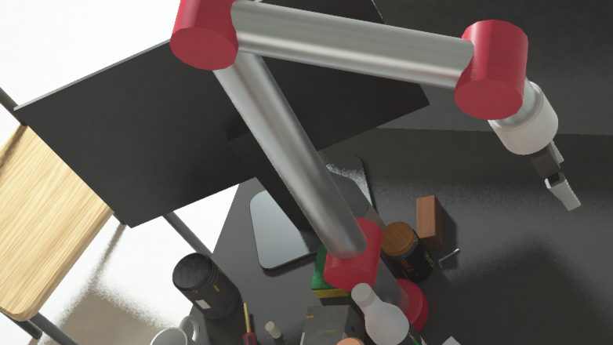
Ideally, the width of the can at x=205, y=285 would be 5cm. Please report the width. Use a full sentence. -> The span of the can at x=205, y=285 from edge to edge is 7cm.
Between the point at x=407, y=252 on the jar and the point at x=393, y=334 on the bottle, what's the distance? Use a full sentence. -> The 3D distance between the point at x=407, y=252 on the jar and the point at x=393, y=334 on the bottle comes to 18cm.
